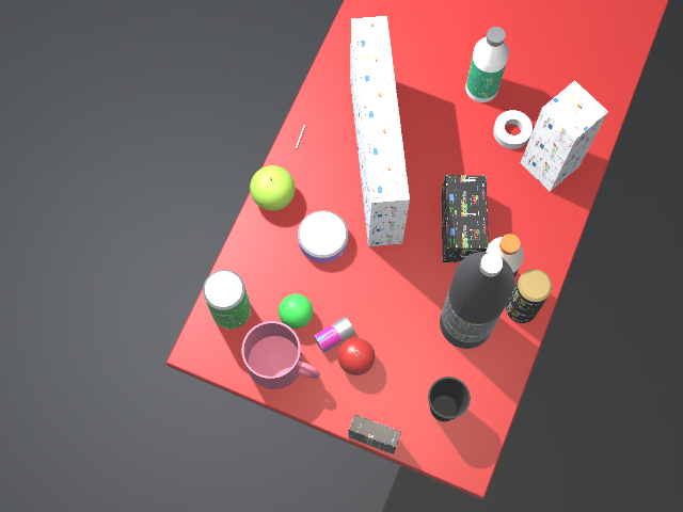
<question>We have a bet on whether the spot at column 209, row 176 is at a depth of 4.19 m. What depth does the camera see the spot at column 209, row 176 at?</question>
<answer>2.75 m</answer>
